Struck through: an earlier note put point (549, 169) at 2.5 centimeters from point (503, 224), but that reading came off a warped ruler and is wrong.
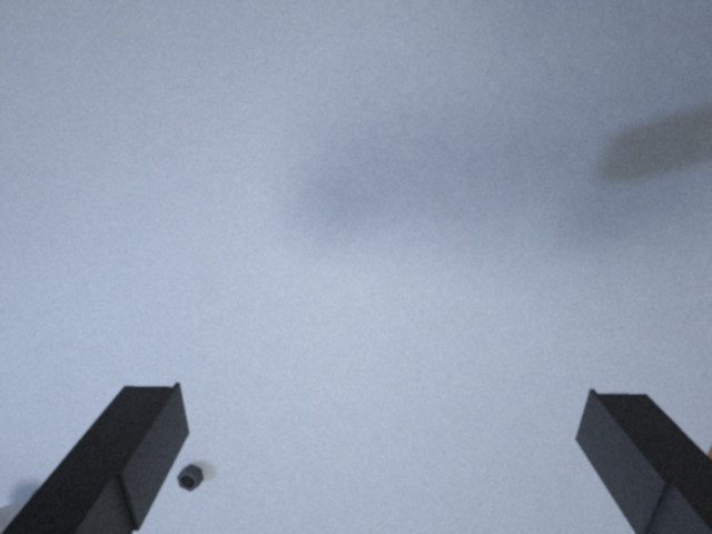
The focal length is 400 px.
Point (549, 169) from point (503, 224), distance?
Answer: I get 3.1 centimeters.
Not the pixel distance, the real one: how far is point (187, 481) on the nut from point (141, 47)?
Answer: About 24.4 centimeters apart.
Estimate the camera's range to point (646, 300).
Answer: Roughly 18.8 centimeters.
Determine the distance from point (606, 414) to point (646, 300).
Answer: ~12.1 centimeters
